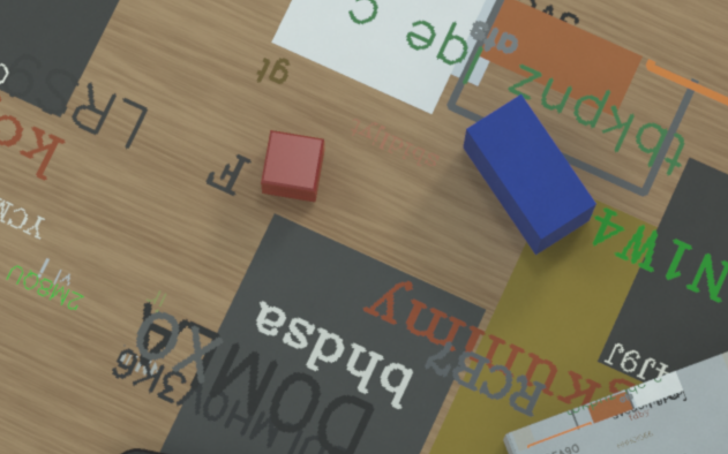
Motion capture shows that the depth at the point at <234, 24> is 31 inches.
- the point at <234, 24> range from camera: 31 inches
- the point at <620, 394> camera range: 30 inches
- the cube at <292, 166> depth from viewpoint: 30 inches
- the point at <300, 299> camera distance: 30 inches
